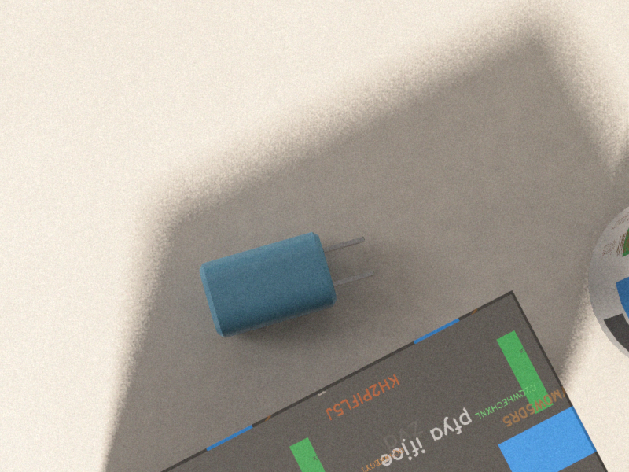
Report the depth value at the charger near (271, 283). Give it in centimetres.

About 61.2 cm.

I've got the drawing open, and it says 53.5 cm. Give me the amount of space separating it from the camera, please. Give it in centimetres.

53.5 cm.

